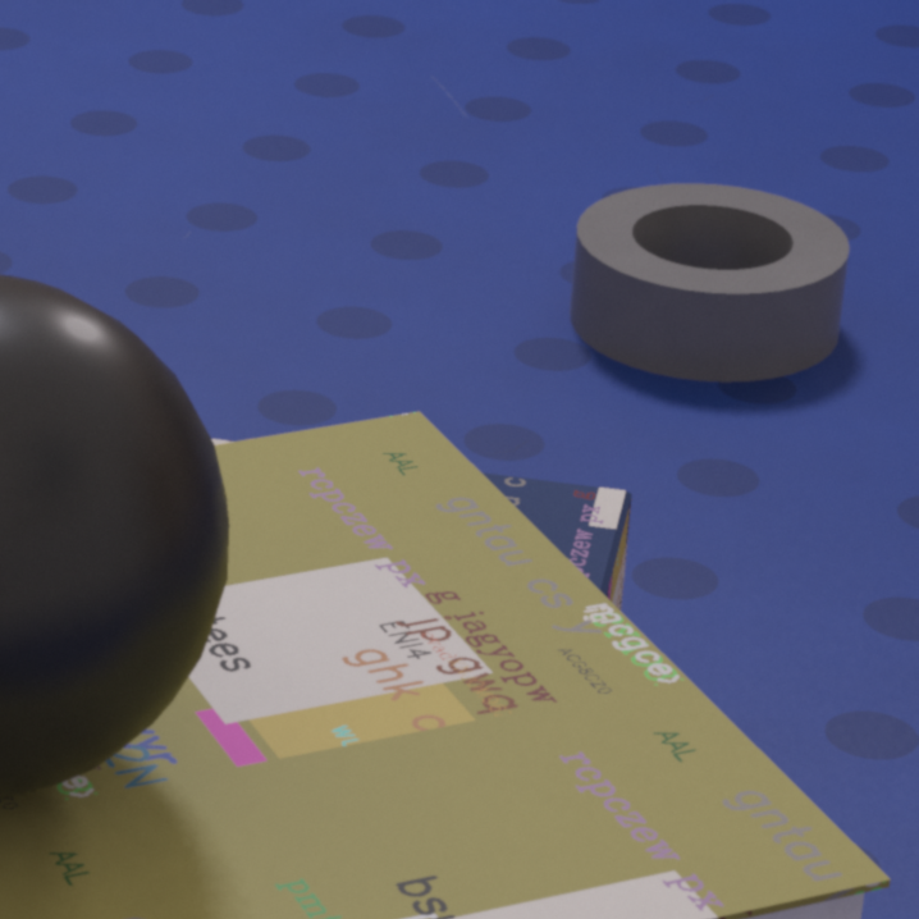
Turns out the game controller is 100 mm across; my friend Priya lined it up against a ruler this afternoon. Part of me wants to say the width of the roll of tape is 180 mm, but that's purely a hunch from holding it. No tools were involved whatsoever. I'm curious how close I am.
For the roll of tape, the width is 53 mm.
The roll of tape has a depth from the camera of 714 mm.
